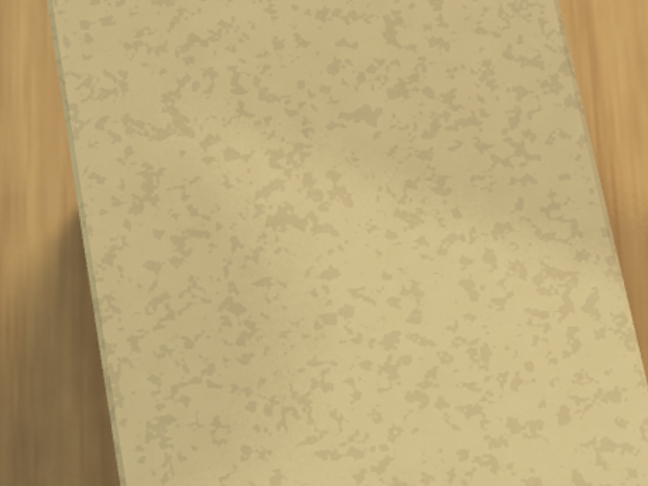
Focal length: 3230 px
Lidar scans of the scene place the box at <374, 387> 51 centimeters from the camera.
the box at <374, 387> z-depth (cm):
51
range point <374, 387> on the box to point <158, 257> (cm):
4.1
